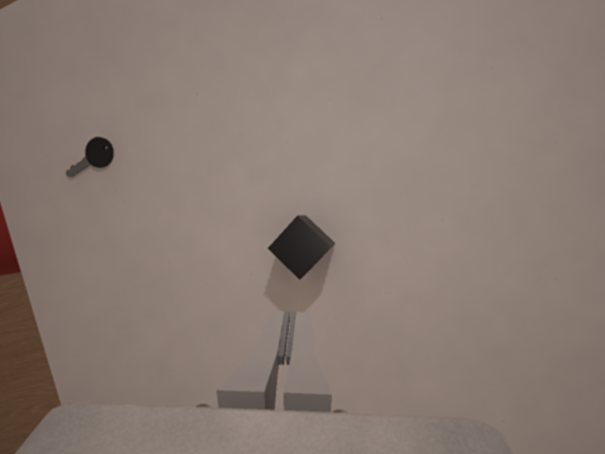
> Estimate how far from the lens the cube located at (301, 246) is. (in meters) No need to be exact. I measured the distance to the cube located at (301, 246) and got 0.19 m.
The cube located at (301, 246) sits 0.19 m from the camera.
